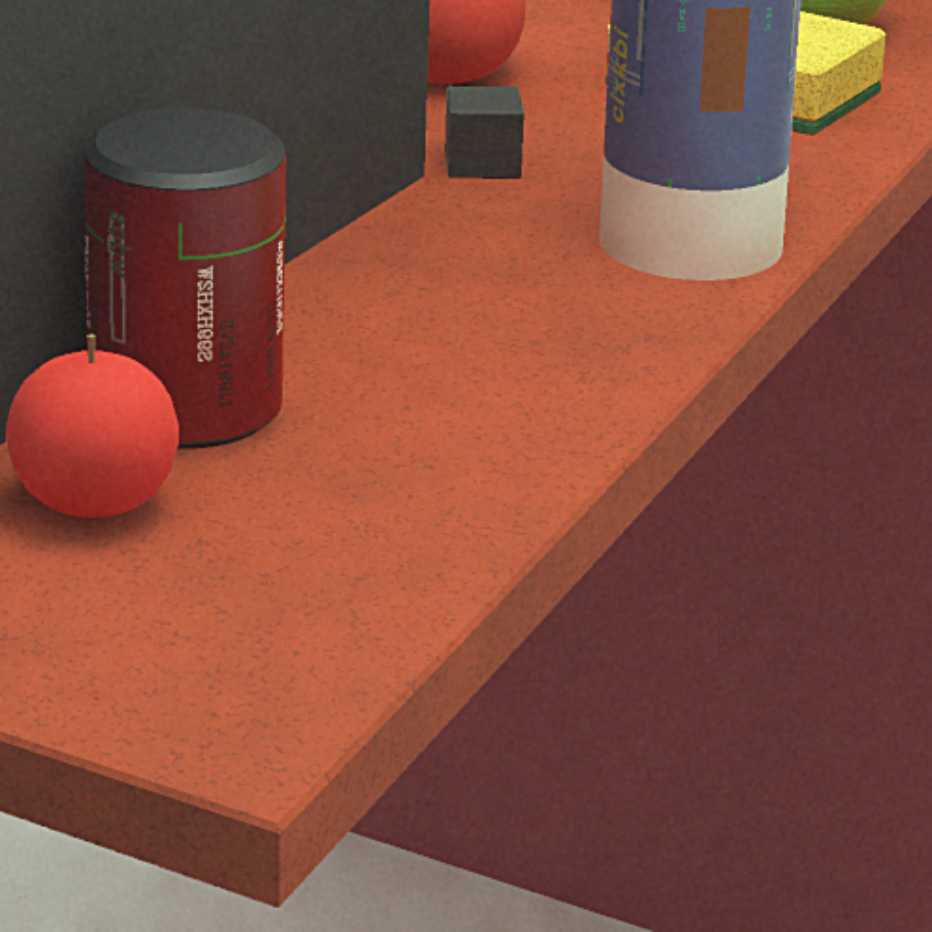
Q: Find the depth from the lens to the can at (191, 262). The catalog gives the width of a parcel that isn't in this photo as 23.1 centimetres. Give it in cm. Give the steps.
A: Physical span ~ 7.2 cm
Edge pixels: (87, 277), (283, 277)
Span in pixels = 283 - 87 = 196 px
Focal length ~ 3150 px
Depth = focal length * physical span / span in pixels = 3150 * 7.2 / 196 = 115.7 cm
